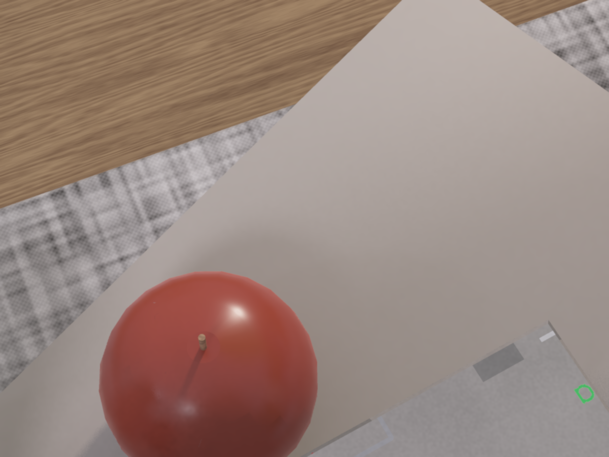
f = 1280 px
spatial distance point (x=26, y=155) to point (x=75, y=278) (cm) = 85.6
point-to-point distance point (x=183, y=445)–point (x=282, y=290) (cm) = 11.2
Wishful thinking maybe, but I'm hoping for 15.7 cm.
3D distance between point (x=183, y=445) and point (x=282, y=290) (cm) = 11.2
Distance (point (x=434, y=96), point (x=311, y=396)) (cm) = 17.6
